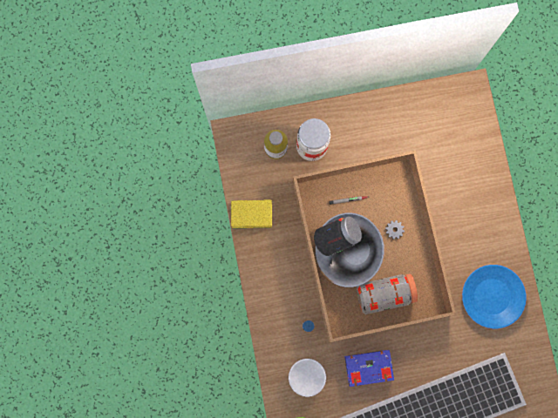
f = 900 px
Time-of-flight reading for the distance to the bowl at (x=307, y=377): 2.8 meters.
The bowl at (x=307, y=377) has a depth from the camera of 2.8 meters.
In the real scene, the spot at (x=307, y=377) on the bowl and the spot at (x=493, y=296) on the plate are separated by 0.64 meters, point to point.
